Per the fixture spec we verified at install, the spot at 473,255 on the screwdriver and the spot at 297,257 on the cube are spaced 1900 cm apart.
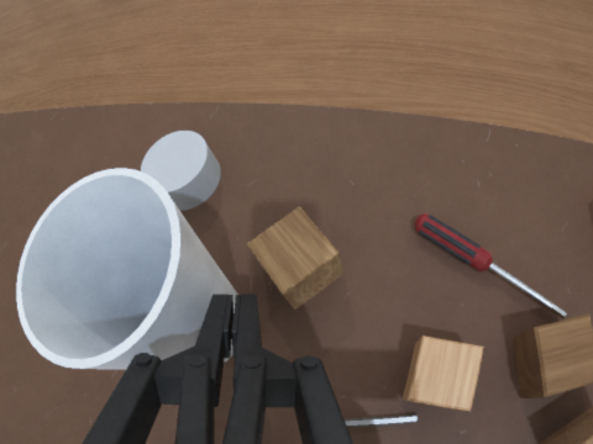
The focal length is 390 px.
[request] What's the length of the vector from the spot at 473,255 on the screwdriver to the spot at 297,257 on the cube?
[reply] About 9.2 cm, going by the photo. Is 1900 cm a typo?
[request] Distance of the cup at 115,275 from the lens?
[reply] 17.2 cm
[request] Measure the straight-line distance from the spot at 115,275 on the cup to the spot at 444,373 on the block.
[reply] 15.8 cm
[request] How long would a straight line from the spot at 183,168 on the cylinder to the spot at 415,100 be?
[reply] 103.9 cm
